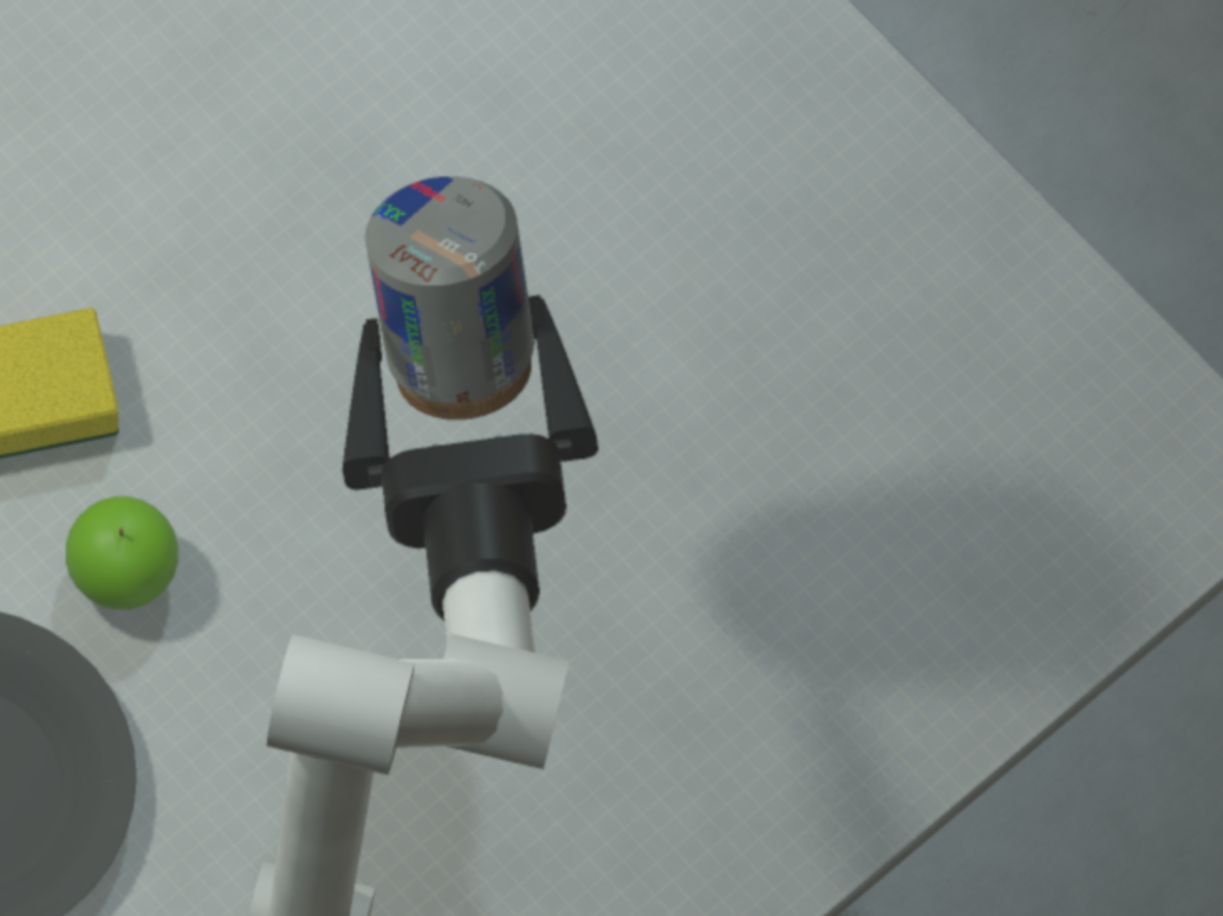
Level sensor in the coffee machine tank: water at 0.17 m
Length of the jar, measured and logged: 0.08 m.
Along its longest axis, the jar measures 0.08 m.
